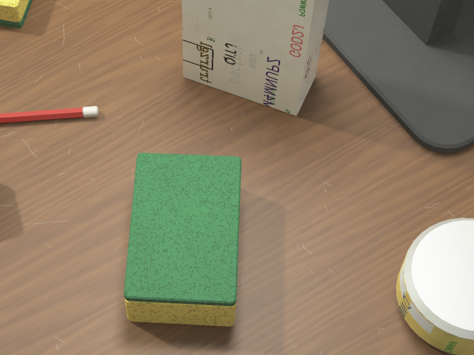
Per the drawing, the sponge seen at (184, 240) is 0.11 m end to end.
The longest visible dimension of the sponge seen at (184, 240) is 0.11 m.
